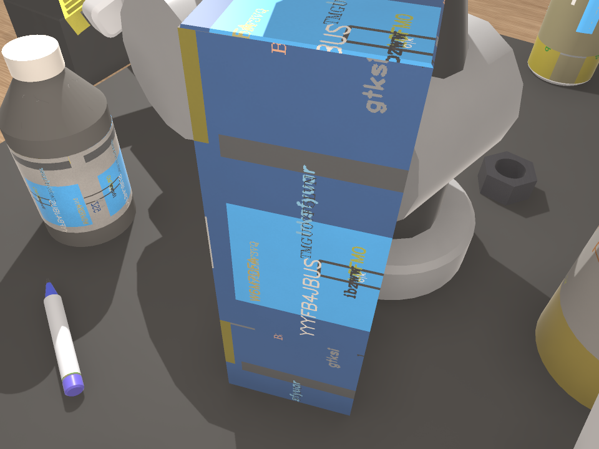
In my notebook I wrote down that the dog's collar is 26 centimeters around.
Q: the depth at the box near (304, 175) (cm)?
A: 17.3 centimetres.
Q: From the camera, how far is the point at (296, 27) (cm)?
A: 14.7 centimetres.
